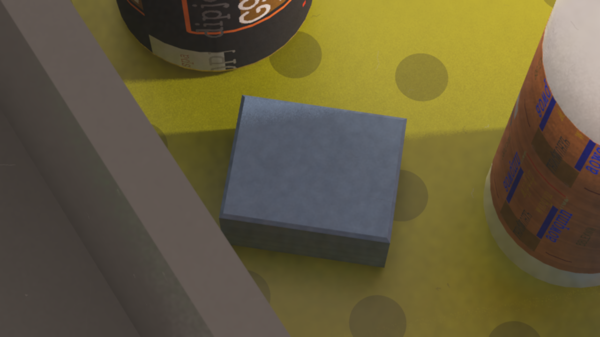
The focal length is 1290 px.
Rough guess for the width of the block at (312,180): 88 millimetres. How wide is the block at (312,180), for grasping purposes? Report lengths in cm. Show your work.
Distance from the camera ≈ 37.9 cm
Edges: (228, 168), (396, 193)
Apparent size = √((396 − 228)² + (193 − 168)²) = 170 px
True size = distance from the camera × apparent size / focal length = 37.9 × 170 / 1290 = 5.0 cm
